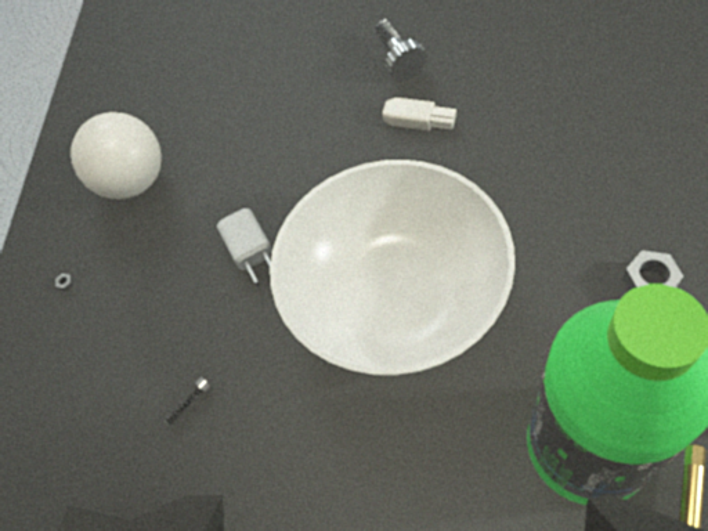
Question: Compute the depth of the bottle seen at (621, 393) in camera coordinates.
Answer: 0.243 meters

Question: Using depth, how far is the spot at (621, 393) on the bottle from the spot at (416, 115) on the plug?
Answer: 0.271 meters

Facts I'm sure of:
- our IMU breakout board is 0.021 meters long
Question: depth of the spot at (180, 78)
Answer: 0.53 meters

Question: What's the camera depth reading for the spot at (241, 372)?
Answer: 0.405 meters

